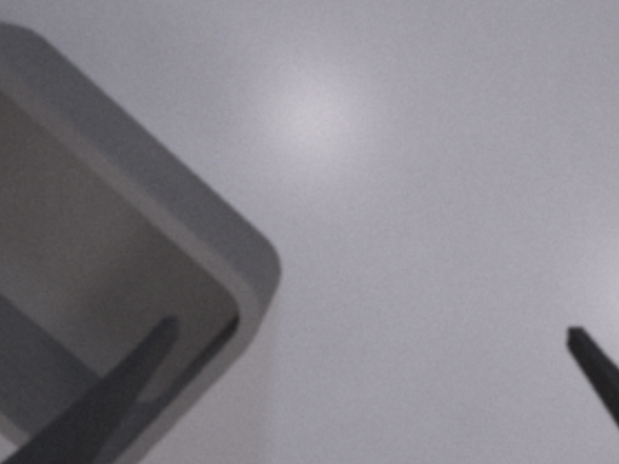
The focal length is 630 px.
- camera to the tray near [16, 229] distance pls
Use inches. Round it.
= 9
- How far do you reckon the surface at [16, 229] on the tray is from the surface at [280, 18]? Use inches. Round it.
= 5
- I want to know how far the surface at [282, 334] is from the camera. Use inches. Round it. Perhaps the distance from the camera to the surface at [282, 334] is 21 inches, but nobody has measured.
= 9
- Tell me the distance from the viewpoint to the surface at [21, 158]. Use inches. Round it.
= 9
